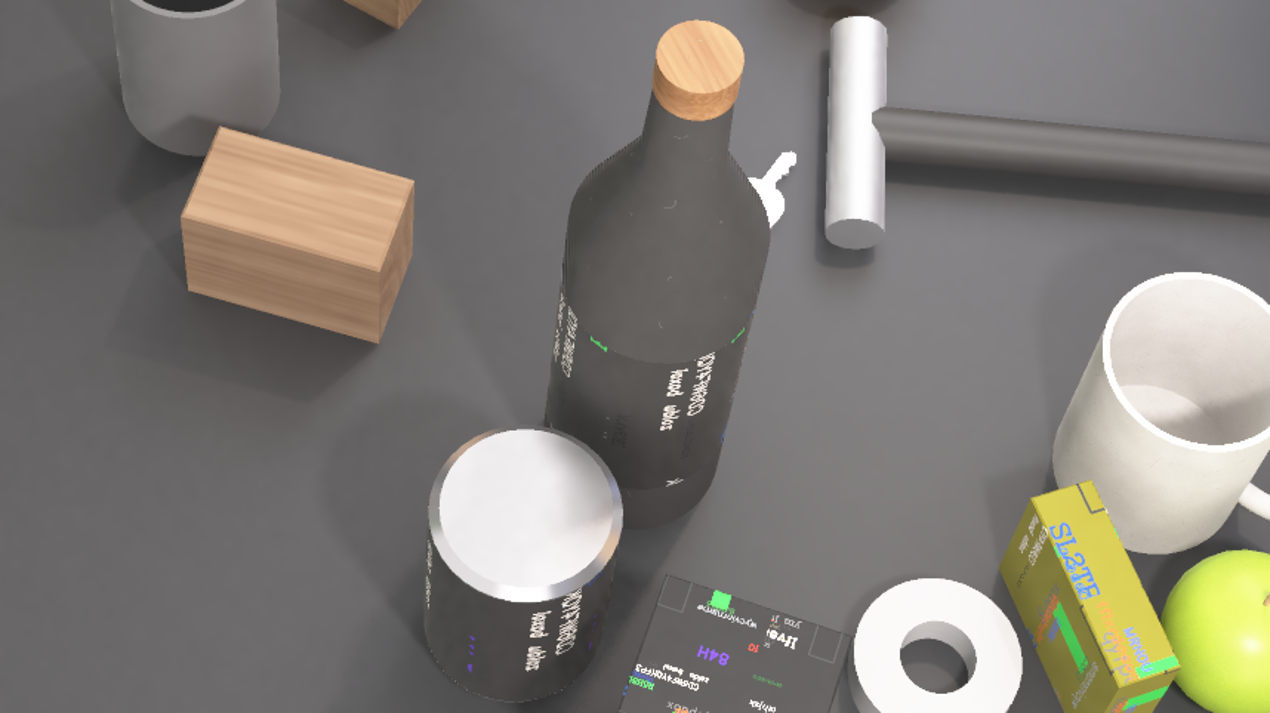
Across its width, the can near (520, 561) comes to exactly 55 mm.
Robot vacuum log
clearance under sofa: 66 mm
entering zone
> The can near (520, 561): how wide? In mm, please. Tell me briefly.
55 mm, as you mentioned.
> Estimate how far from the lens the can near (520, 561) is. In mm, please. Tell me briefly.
The camera is 824 mm from the can near (520, 561).
